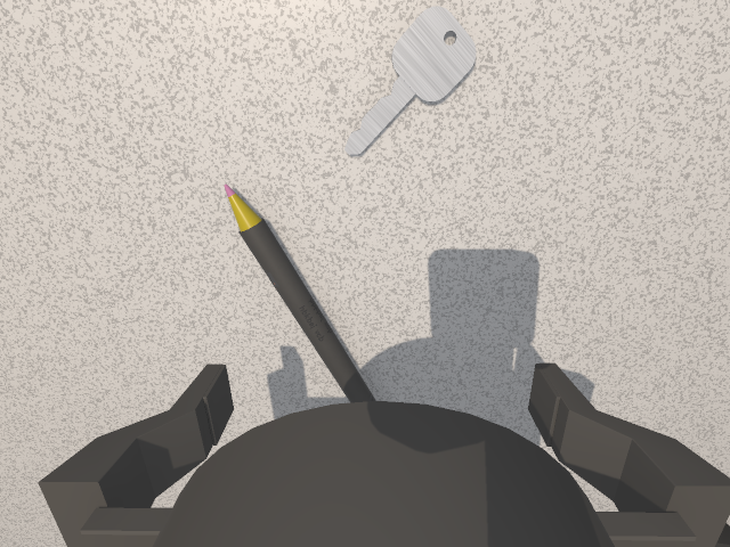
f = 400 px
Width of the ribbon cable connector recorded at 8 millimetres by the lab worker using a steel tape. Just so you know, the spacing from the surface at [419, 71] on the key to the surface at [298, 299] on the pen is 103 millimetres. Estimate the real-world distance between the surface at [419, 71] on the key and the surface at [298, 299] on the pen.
103 millimetres
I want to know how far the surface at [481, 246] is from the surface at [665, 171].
Straight line: 77 millimetres.
